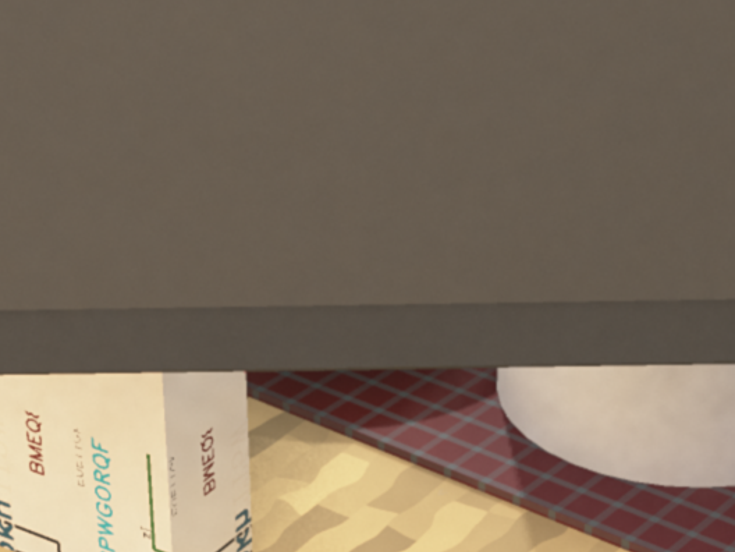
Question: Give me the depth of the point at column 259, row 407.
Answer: 23 inches.

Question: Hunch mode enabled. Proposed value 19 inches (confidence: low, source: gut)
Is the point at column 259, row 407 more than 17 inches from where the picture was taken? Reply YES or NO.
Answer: YES.

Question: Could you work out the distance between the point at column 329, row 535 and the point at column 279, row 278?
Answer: 7 inches.

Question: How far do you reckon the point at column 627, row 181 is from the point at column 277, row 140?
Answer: 2 inches.

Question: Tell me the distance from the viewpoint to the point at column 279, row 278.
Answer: 14 inches.

